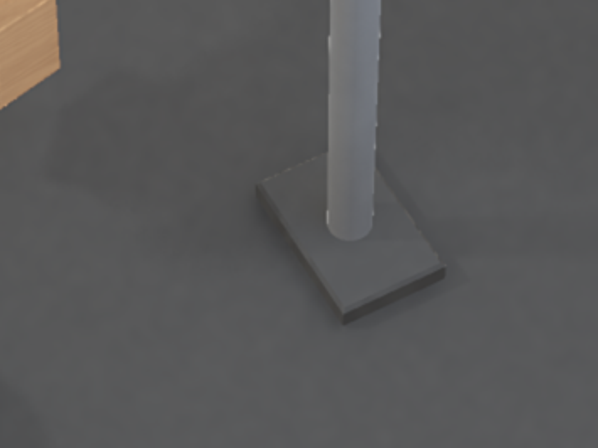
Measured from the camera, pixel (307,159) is 1.43 metres away.
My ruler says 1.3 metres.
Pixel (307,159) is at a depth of 1.3 metres.
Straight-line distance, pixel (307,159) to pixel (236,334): 0.1 metres.
